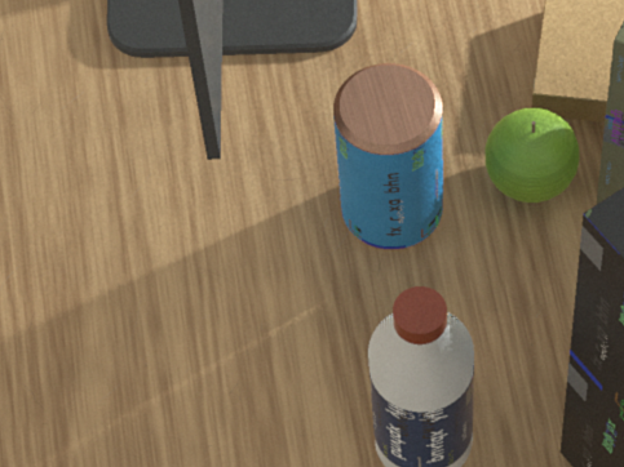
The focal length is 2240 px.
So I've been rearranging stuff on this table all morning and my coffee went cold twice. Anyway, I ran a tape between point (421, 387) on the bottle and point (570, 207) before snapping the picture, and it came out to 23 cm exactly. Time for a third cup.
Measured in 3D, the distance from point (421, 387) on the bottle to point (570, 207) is 23 cm.
